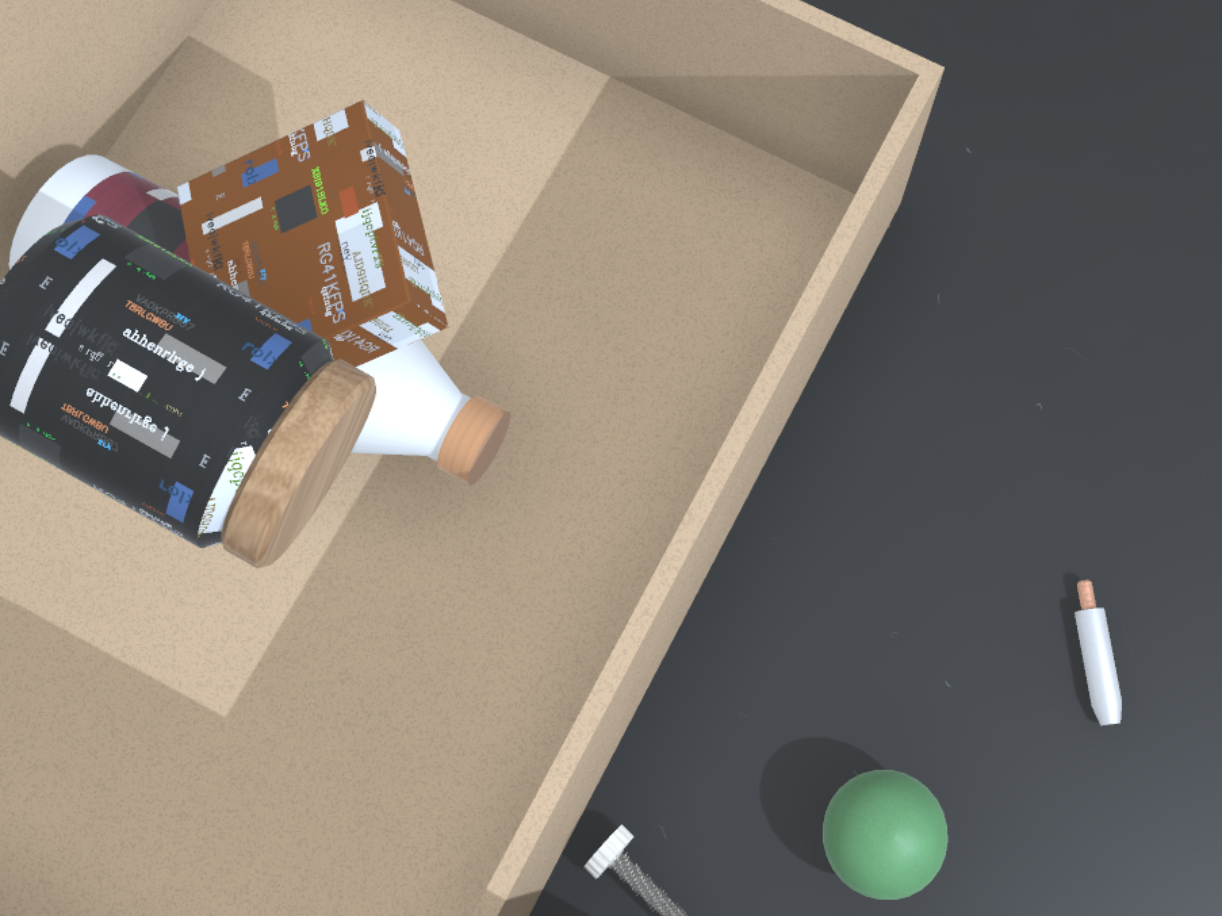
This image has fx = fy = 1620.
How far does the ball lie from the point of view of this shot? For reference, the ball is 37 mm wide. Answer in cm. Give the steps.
Real span: about 3.7 cm, as given
Edges: (823, 834), (946, 834)
Span in the image = 946 - 823 = 123 px
Depth = focal length * real span / span in the image = 1620 * 3.7 / 123 = 48.7 cm
